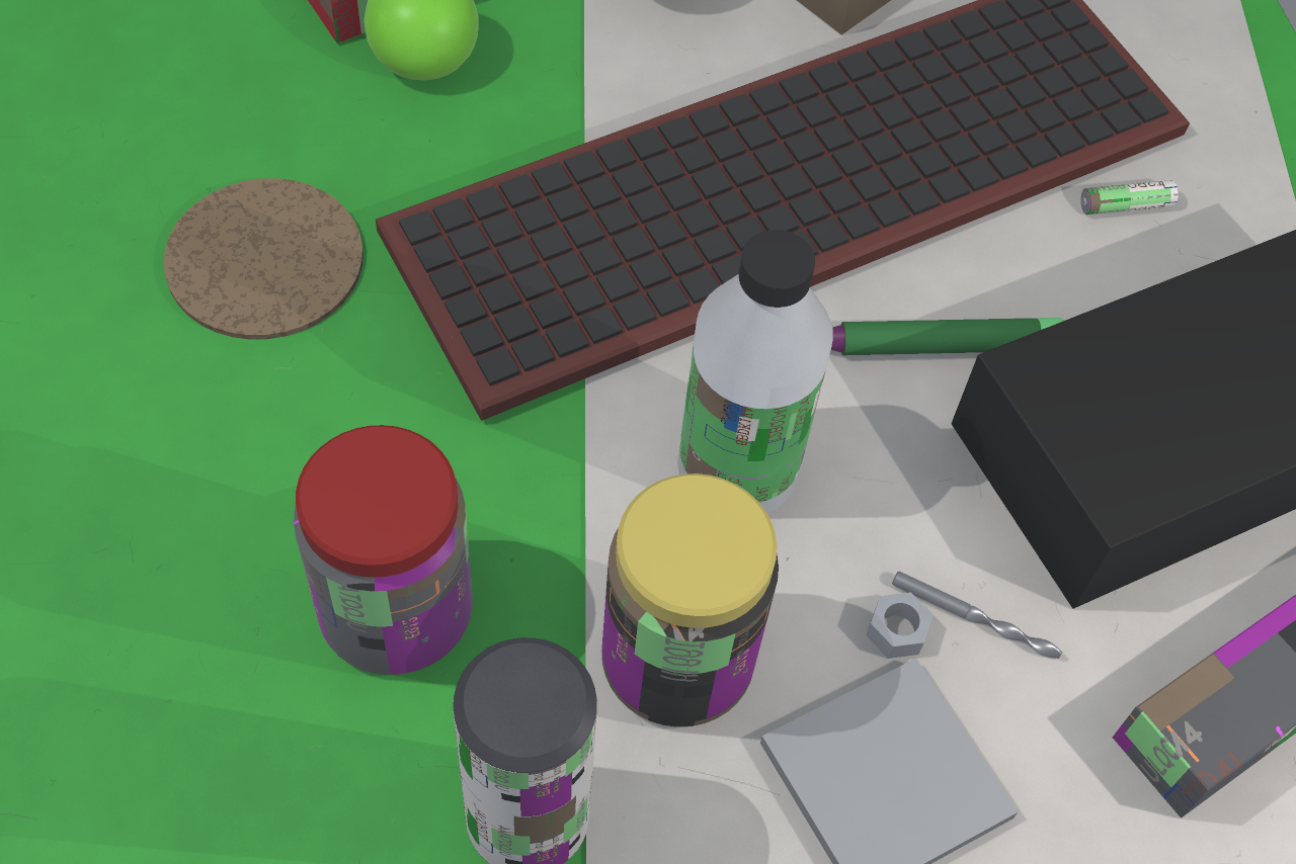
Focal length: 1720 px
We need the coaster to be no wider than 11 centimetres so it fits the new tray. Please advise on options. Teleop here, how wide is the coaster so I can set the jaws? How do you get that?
Distance from the camera ≈ 88.8 cm
Edge pixels: (165, 275), (361, 242)
Size in the image = √((361 - 165)² + (275 - 242)²) = 199 px
True size = distance from the camera × size in the image / focal length = 88.8 × 199 / 1720 = 10.3 cm
